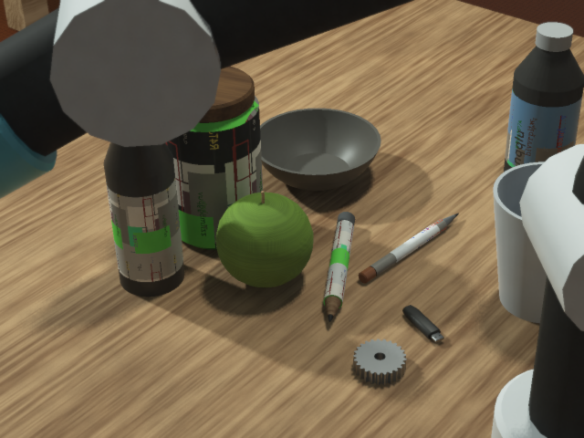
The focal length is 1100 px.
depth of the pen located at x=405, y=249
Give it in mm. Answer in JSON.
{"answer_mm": 903}

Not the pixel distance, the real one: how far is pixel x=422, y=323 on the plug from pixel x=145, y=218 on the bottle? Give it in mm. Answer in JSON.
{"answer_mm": 223}

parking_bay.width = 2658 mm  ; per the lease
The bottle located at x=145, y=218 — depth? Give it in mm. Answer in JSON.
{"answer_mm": 830}

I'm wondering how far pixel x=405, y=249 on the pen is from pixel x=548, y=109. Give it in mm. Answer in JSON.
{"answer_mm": 176}

